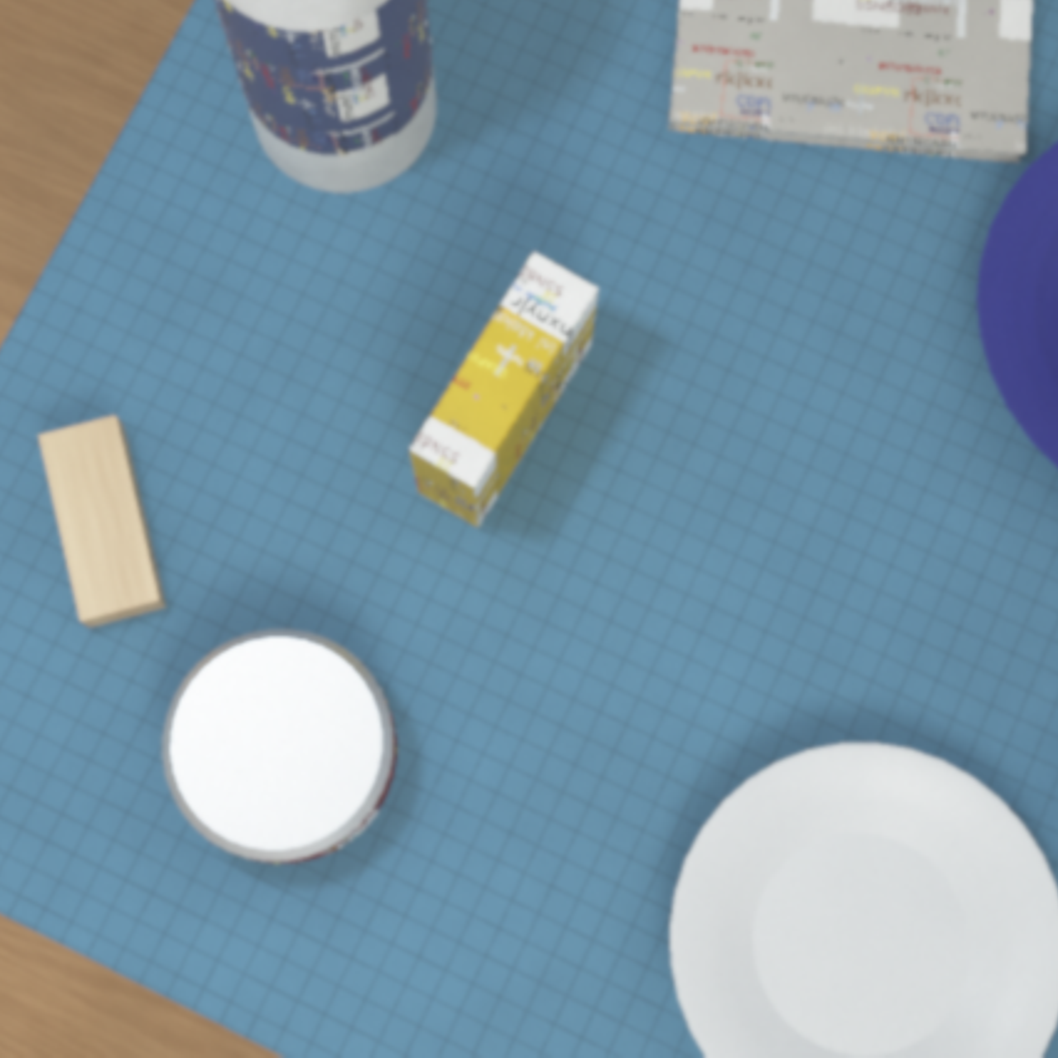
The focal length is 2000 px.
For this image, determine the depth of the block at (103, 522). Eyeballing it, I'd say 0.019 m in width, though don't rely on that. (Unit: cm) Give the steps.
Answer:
Real size ≈ 3.2 cm
Opposite edges: (59, 531), (141, 512)
Apparent size = sqrt((141 - 59)^2 + (531 - 512)^2) = 84 px
Distance = focal length * real size / apparent size = 2000 * 3.2 / 84 = 76.2 cm
